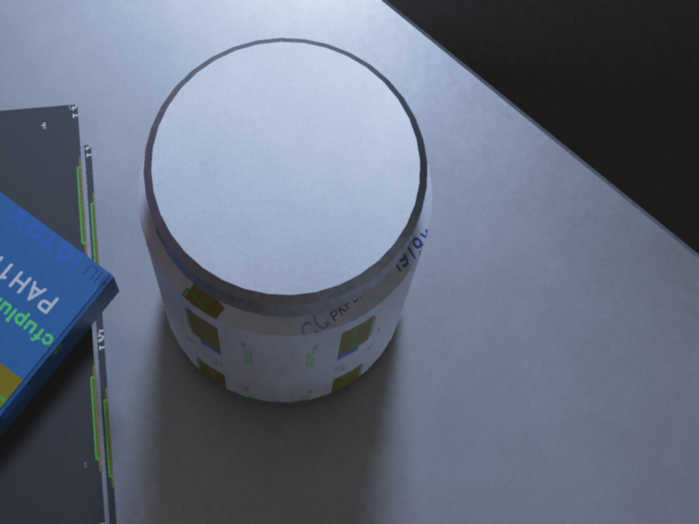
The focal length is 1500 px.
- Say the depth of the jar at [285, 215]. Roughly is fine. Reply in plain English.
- About 14 inches.
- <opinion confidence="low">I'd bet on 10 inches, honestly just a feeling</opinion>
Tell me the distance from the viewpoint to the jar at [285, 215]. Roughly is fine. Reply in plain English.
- 14 inches from the camera.
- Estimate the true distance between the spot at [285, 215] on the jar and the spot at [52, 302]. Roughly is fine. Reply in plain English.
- The distance is about 3 inches.
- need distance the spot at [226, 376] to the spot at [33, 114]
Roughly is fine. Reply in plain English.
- 4 inches
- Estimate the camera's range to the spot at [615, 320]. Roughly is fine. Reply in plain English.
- It's 18 inches away.
